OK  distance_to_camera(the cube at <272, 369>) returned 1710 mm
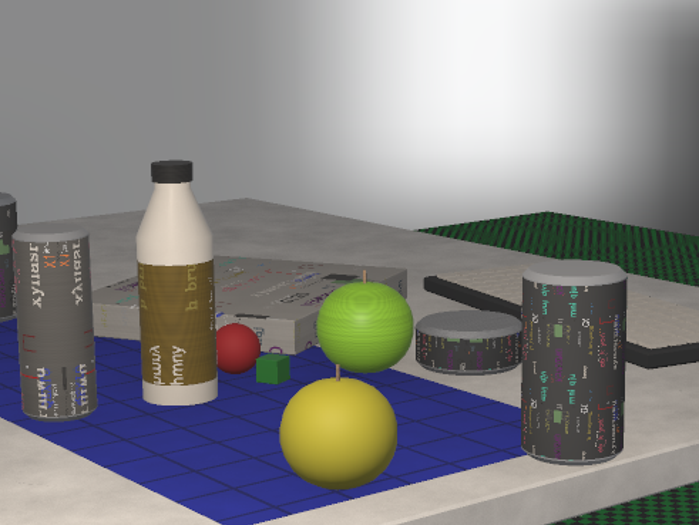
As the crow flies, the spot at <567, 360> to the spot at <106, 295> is 744 mm.
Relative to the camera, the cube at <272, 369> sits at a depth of 1710 mm.
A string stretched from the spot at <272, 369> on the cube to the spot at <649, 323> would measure 444 mm.
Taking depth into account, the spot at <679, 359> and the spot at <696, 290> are 402 mm apart.
